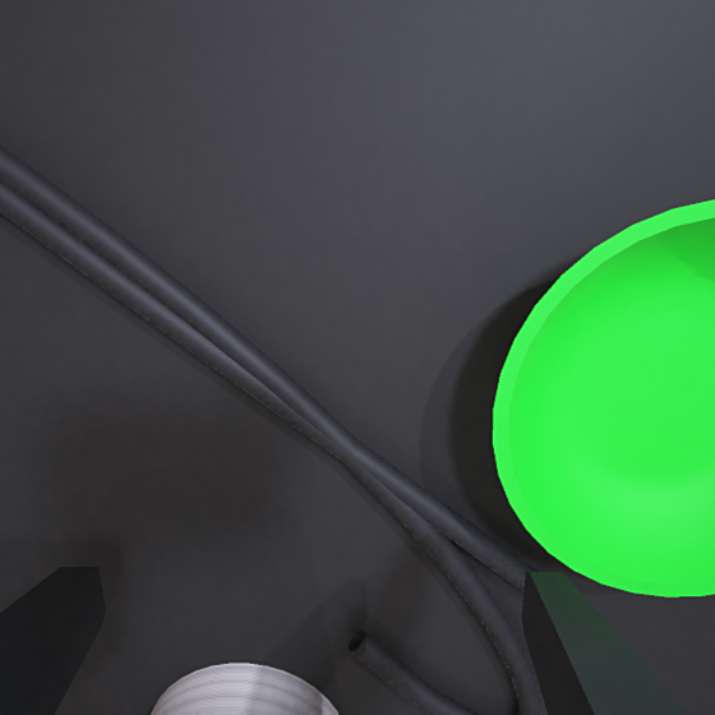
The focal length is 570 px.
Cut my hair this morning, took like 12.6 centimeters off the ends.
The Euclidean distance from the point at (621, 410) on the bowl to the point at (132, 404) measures 11.1 centimeters.
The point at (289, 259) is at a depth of 12.3 centimeters.
